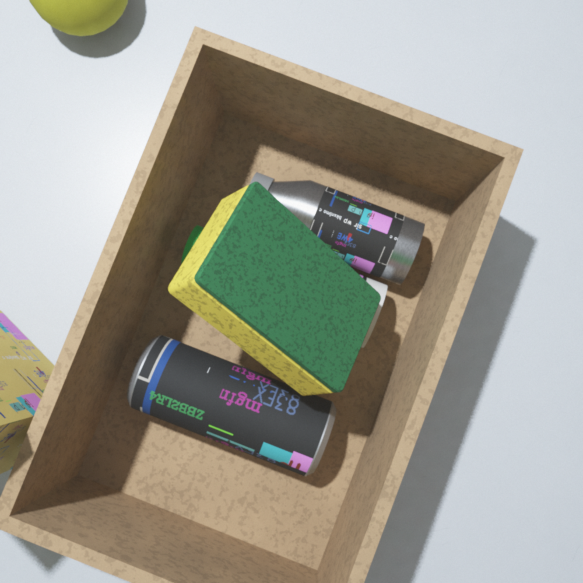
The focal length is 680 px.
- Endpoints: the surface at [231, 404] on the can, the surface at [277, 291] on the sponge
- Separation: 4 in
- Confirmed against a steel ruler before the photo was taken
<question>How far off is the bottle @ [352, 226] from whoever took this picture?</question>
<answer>approx. 17.7 in</answer>
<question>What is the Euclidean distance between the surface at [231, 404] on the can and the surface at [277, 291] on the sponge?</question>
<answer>4 in</answer>
